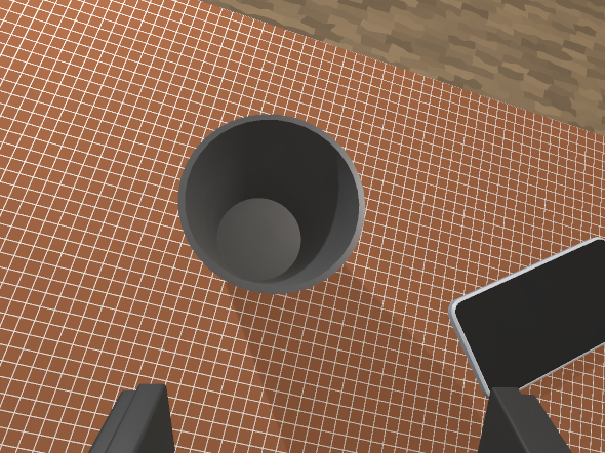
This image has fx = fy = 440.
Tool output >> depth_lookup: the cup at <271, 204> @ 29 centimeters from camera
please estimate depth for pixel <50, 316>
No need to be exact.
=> 26 centimeters.
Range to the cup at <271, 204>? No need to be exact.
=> 29 centimeters.
